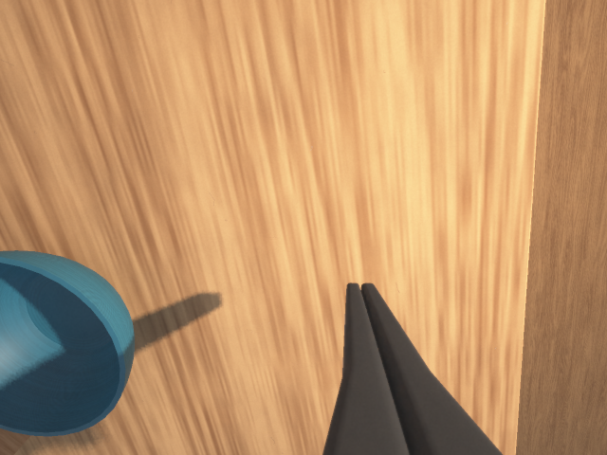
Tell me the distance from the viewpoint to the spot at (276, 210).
~185 mm
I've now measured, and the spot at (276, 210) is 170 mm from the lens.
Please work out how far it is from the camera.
170 mm
